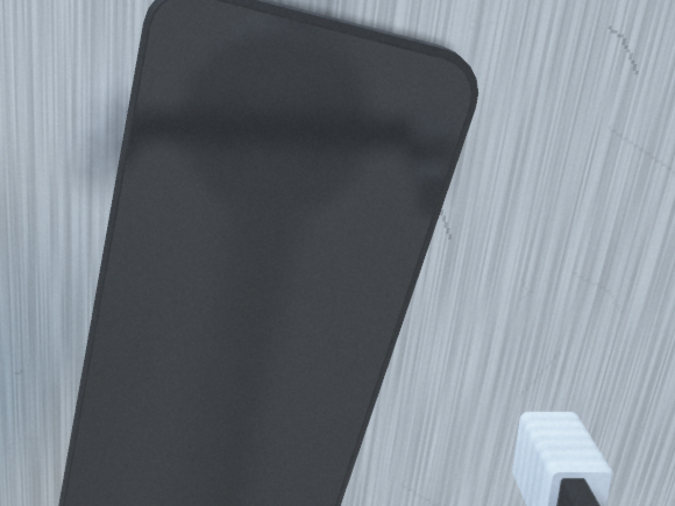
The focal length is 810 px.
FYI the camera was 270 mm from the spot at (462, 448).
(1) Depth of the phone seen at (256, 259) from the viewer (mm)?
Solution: roughly 231 mm
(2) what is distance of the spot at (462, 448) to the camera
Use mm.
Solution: 270 mm
